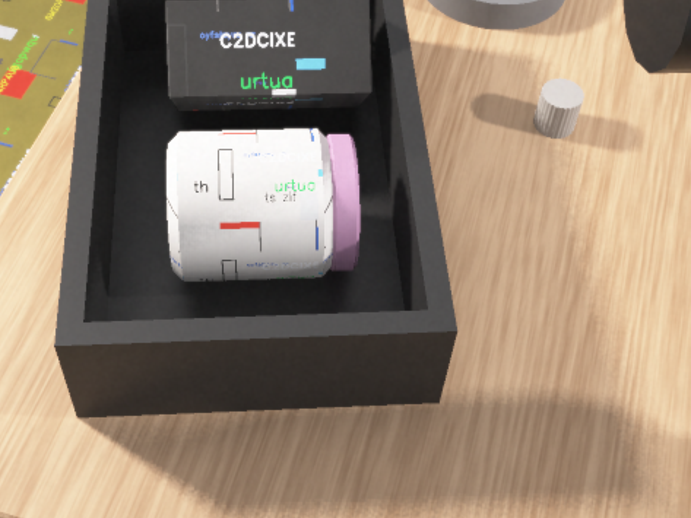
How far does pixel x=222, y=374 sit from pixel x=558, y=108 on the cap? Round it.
12 inches

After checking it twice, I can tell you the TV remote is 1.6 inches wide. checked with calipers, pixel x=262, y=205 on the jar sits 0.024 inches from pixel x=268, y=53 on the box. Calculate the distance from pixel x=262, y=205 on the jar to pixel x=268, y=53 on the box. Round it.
That 0.024 inches doesn't fit this picture. I'd estimate 5 inches.

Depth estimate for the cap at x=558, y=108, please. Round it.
28 inches

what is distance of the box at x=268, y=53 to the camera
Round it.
25 inches

